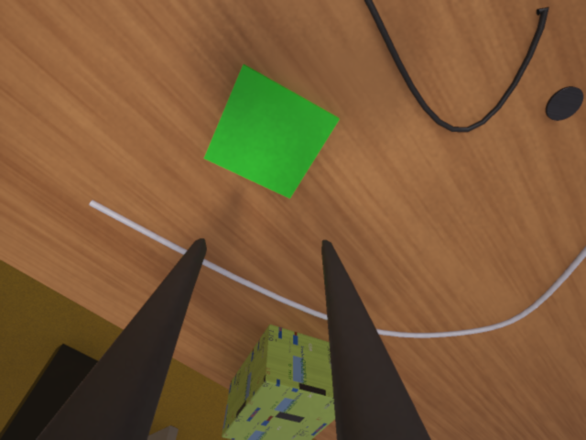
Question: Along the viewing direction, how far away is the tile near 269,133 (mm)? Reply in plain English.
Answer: Estimated at 194 mm.

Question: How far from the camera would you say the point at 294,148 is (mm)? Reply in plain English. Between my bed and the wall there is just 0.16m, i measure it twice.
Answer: Around 199 mm.

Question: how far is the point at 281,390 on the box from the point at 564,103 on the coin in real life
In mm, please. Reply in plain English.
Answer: Around 266 mm.

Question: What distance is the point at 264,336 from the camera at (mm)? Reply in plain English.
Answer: It's about 298 mm away.

